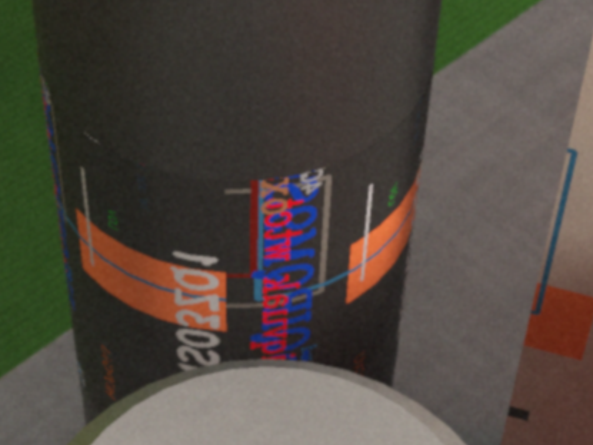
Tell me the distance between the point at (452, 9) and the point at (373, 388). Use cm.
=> Looks like 139.8 cm.
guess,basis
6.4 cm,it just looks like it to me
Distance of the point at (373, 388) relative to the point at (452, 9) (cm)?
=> About 139.8 cm apart.
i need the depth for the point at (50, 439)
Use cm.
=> Roughly 32.5 cm.
